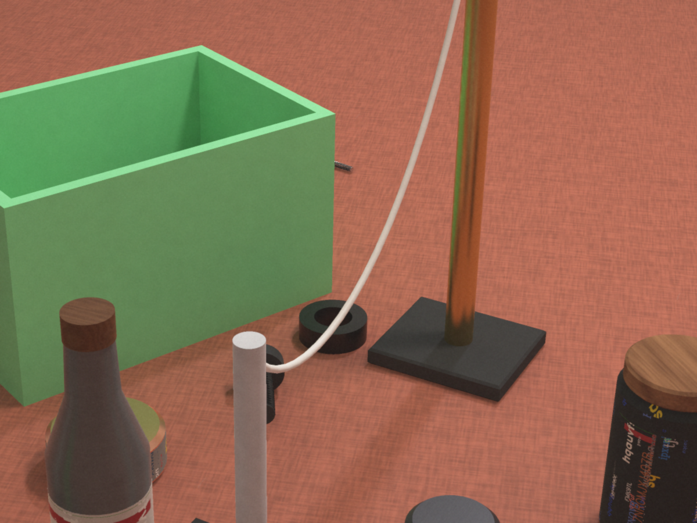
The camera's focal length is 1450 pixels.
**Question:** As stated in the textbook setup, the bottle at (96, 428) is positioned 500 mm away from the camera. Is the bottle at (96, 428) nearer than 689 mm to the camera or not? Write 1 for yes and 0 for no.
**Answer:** 1

